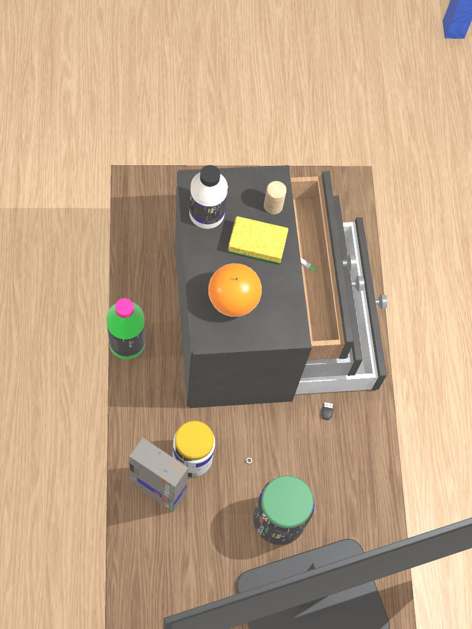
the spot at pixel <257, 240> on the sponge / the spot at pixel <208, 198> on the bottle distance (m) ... 0.11
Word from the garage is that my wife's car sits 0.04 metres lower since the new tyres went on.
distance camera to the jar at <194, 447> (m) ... 1.71
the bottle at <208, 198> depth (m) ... 1.61
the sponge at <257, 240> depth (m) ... 1.67
